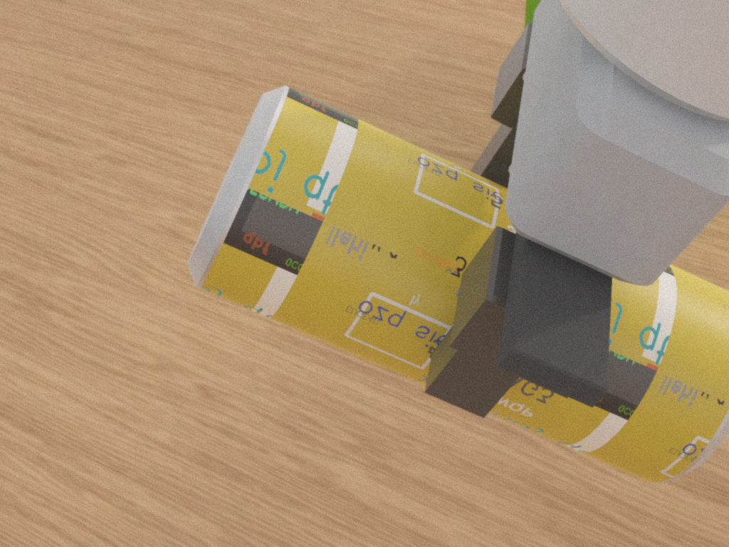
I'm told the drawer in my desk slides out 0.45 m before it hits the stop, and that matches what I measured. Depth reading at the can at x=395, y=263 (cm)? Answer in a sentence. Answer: The can at x=395, y=263 is at a depth of 26.2 cm.
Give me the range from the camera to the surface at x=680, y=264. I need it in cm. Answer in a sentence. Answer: Seen from the camera, the surface at x=680, y=264 lies at a depth of 204.9 cm.
